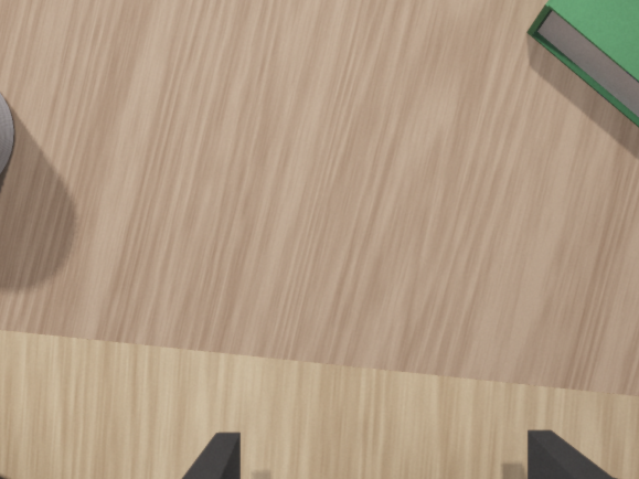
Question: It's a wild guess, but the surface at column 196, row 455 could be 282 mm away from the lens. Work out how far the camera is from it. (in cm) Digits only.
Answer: 19.2

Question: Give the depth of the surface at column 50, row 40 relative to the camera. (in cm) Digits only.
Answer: 19.7

